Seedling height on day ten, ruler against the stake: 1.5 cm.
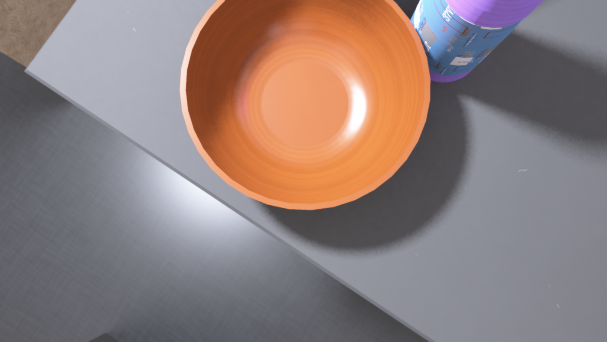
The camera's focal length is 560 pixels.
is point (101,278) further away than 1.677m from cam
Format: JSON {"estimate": false}
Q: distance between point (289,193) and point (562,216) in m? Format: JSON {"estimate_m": 0.164}
